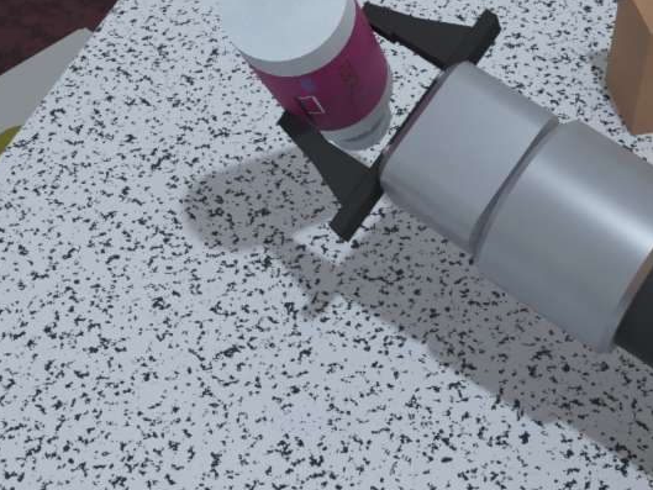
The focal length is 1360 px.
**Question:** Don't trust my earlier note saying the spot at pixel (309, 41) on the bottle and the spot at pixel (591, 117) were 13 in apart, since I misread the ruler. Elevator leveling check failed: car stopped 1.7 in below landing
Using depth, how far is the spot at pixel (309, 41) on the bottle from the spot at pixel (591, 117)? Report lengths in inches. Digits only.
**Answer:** 9.3

